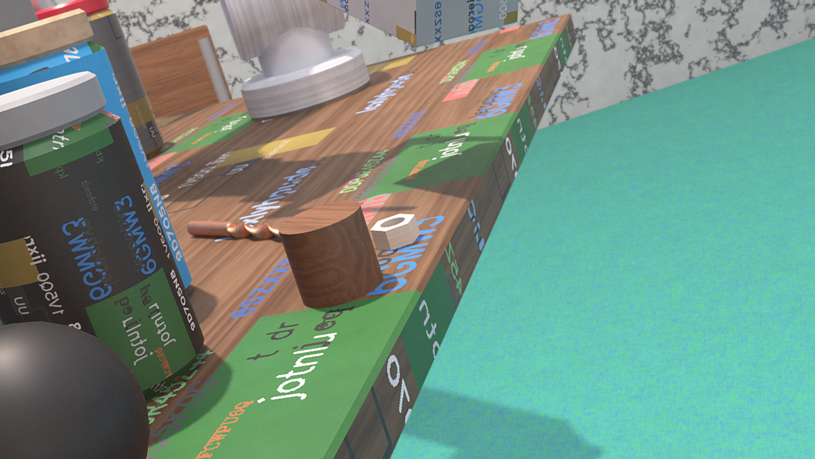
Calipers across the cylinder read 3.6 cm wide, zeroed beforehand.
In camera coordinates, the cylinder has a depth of 42.2 cm.
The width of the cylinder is 3.6 cm.
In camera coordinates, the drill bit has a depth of 57.9 cm.
